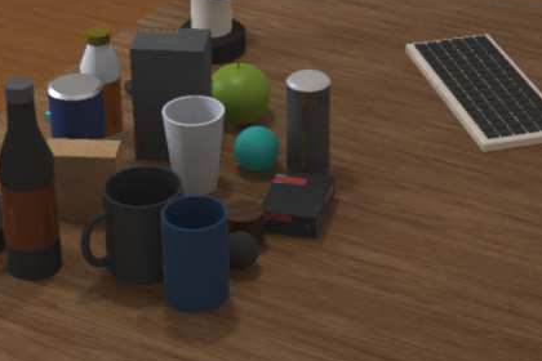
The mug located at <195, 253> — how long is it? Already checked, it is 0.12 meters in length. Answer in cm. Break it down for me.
Actual size: about 12.0 cm (from the question)
No estimate is needed, so the answer is 12.0 cm.
